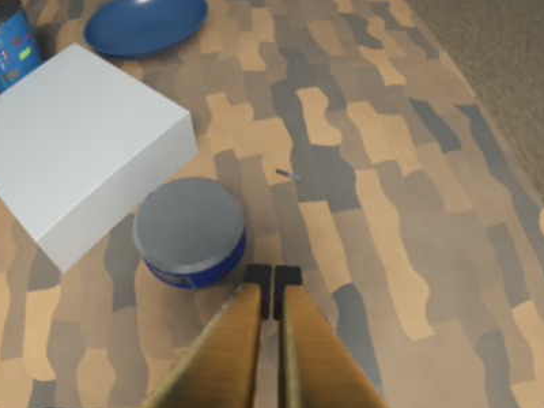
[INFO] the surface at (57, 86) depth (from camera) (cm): 38.6
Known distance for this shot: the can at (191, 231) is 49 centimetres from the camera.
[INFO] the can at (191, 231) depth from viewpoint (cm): 49
